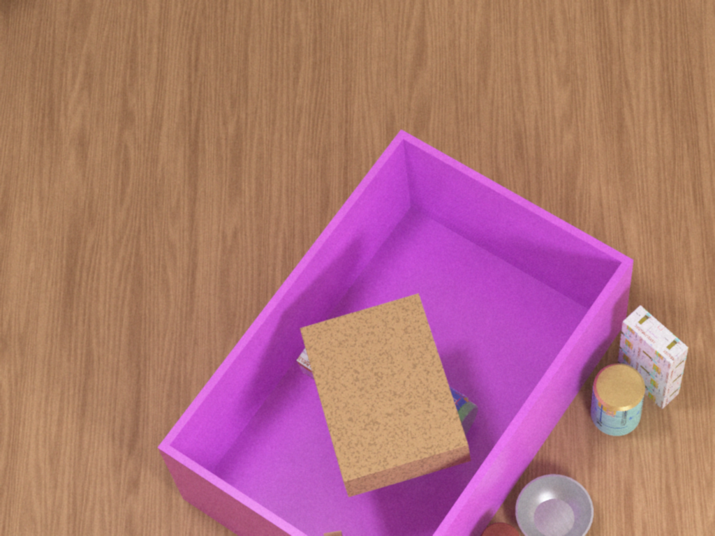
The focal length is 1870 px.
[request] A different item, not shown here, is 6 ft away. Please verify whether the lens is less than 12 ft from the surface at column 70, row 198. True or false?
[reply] true
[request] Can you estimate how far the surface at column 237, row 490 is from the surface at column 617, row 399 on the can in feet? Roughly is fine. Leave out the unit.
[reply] 2
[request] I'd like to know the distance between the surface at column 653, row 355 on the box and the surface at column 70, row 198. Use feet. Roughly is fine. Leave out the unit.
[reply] 3
